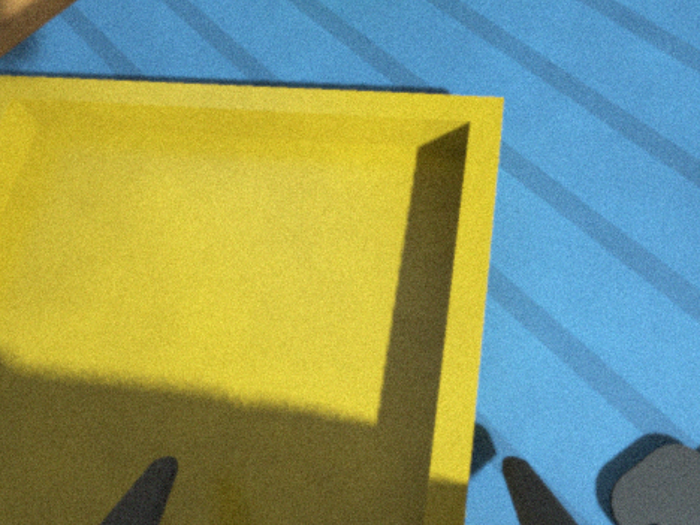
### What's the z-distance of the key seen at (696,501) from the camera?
around 0.137 metres

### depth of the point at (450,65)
around 0.192 metres

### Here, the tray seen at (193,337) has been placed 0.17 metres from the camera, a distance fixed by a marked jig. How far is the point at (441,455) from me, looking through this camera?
around 0.135 metres

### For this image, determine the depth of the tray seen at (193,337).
0.17 metres

